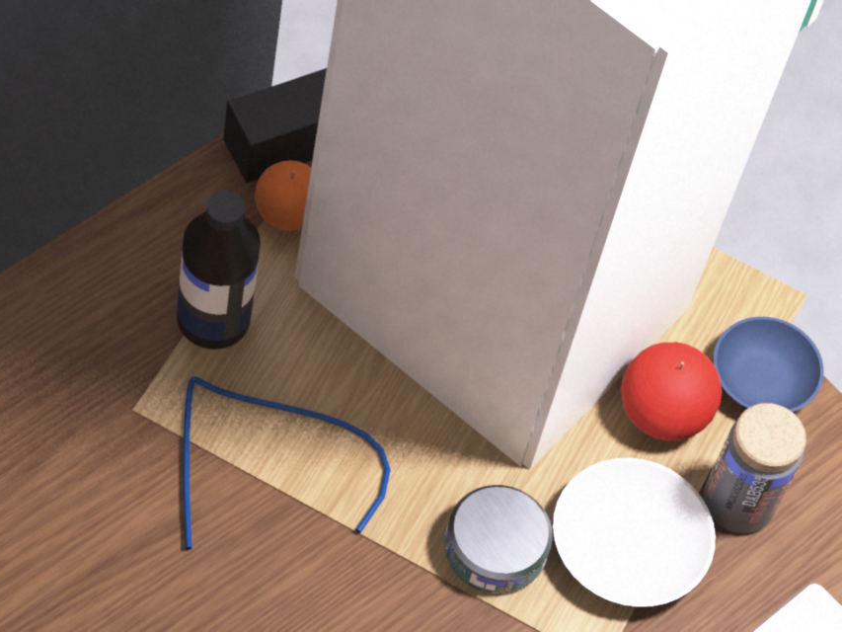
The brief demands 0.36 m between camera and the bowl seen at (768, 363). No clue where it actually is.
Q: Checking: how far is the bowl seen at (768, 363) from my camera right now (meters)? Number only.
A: 2.41
